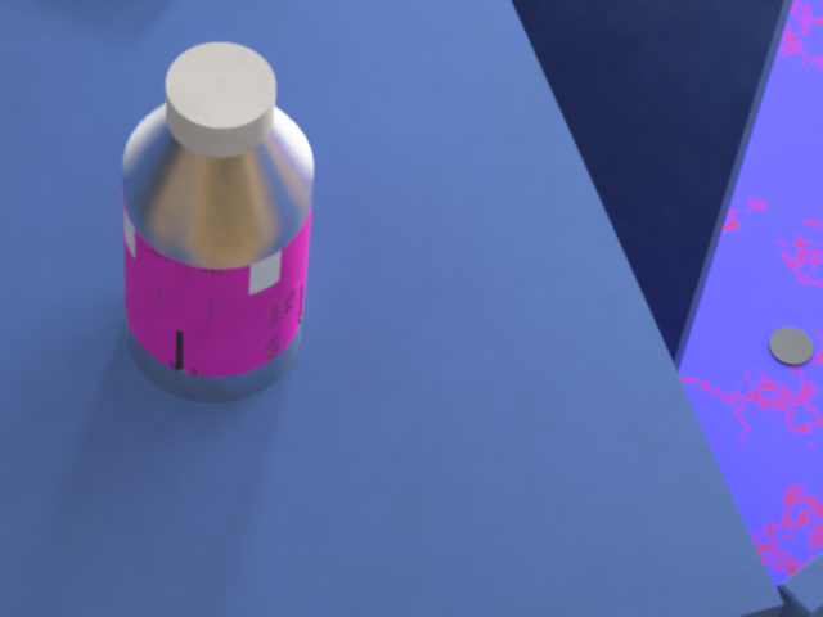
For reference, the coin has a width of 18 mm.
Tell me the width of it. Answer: 18 mm
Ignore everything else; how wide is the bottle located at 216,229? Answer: 41 mm
